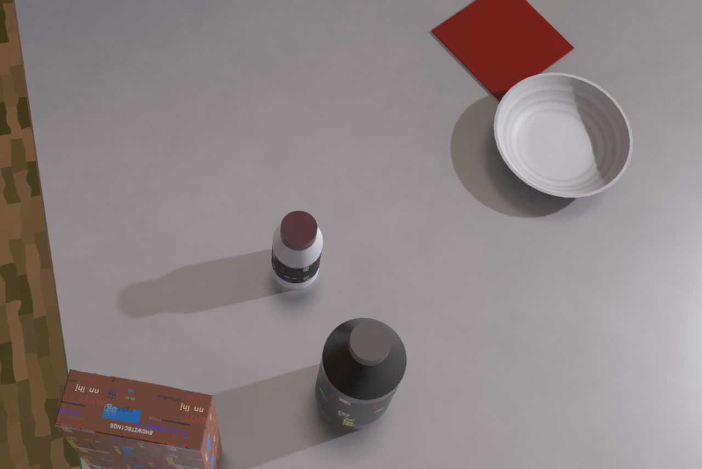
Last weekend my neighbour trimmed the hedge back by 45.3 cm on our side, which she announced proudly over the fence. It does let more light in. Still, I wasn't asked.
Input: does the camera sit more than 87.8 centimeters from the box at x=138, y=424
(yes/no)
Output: No.
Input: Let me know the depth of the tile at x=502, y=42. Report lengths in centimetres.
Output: Somewhere near 100.8 centimeters.
